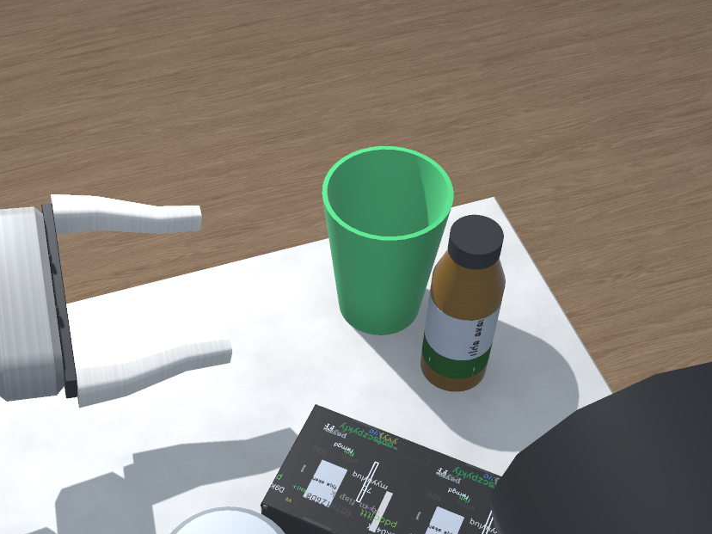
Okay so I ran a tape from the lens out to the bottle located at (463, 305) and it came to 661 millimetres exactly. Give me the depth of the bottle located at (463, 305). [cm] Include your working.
Depth ≈ 66.1 cm (your figure)
There's nothing to calculate: the depth is 66.1 cm.
